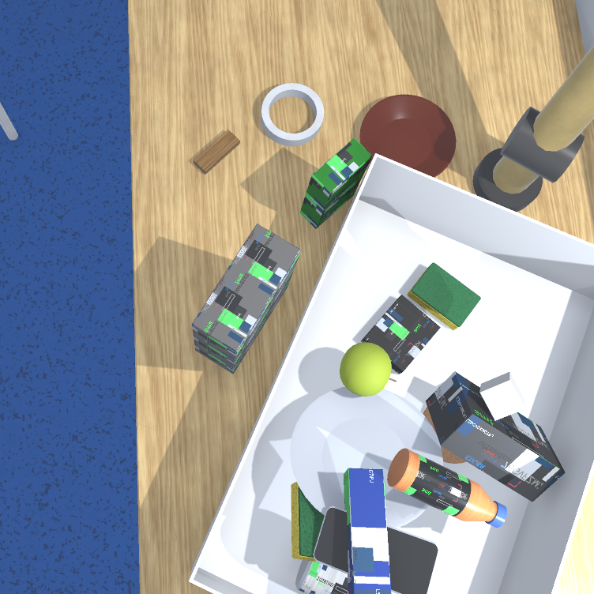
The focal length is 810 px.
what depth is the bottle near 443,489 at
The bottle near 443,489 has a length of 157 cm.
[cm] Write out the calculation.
157 cm can't be right, so I'll go by the picture.
True span ≈ 15.7 cm
Edge pixels: (391, 463), (504, 518)
Span in pixels = √((504 − 391)² + (518 − 463)²) = 126 px
Depth = focal length × true span / span in pixels = 810 × 15.7 / 126 = 100.9 cm
